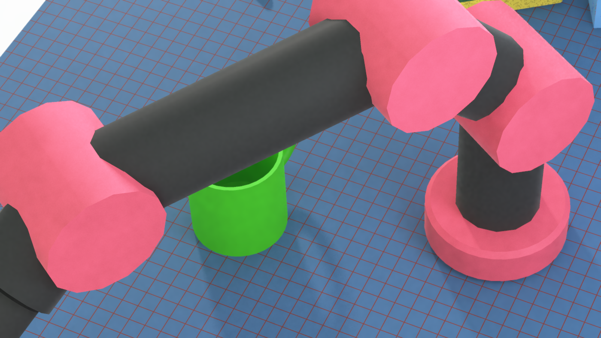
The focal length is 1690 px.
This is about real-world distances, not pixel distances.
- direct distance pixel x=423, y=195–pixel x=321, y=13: 11.6 inches
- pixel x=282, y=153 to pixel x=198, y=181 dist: 8.1 inches
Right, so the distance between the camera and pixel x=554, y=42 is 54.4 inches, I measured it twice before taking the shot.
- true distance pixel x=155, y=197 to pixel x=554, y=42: 19.2 inches
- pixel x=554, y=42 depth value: 54.4 inches
